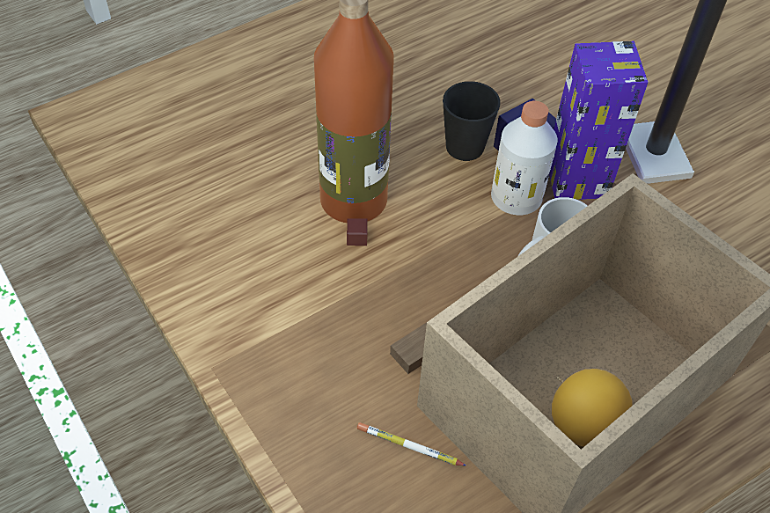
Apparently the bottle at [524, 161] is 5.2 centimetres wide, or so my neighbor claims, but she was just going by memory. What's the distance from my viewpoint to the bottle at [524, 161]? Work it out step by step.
Real size ≈ 6.4 cm
Edge pixels: (498, 151), (551, 163)
Size in pixels = √((551 - 498)² + (163 - 151)²) = 54 px
Focal length ≈ 930 px
Depth = focal length × real size / size in pixels = 930 × 6.4 / 54 = 110.2 cm
